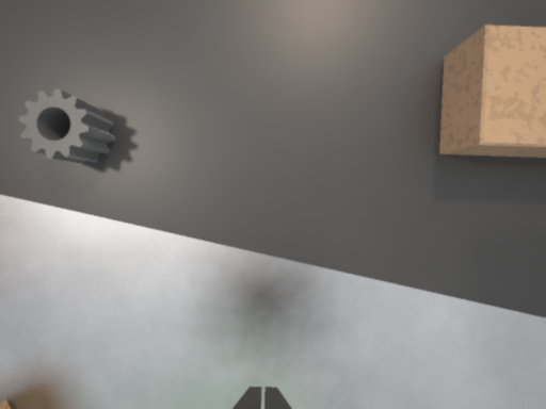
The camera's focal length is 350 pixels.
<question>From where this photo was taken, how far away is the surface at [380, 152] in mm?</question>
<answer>Approx. 141 millimeters</answer>
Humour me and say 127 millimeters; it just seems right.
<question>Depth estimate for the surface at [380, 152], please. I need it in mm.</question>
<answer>Approx. 141 millimeters</answer>
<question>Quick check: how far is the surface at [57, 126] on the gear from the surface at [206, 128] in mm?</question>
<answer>Approx. 54 millimeters</answer>
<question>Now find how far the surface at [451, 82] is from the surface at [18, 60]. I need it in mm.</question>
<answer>Approx. 168 millimeters</answer>
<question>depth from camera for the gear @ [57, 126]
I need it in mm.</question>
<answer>Approx. 129 millimeters</answer>
